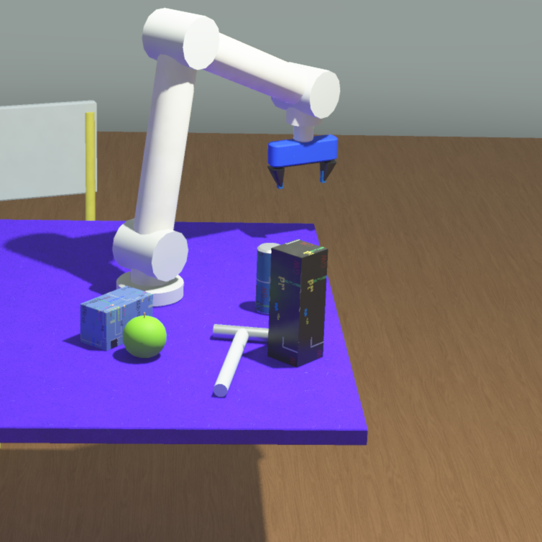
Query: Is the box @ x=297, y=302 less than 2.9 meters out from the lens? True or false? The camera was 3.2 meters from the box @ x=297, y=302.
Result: False
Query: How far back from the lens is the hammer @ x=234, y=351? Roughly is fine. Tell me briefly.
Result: The range from the camera to the hammer @ x=234, y=351 is 3.2 meters.
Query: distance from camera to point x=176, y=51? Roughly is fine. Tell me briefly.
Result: The camera sees point x=176, y=51 at a depth of 3.4 meters.
